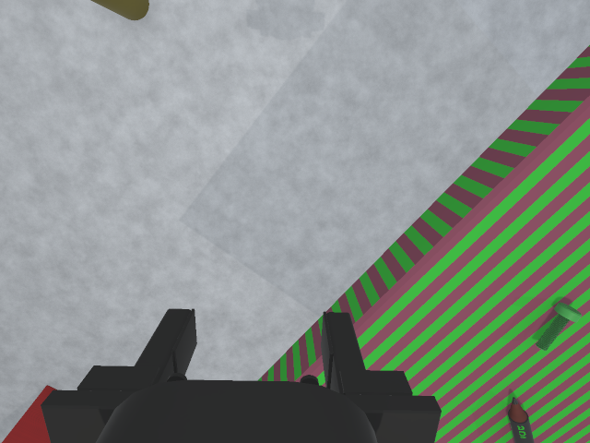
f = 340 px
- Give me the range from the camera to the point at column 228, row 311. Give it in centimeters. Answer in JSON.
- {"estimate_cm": 126.5}
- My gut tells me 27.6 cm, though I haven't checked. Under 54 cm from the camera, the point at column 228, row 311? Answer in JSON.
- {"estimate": false}
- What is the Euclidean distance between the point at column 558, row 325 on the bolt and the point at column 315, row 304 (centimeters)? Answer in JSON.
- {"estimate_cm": 114.7}
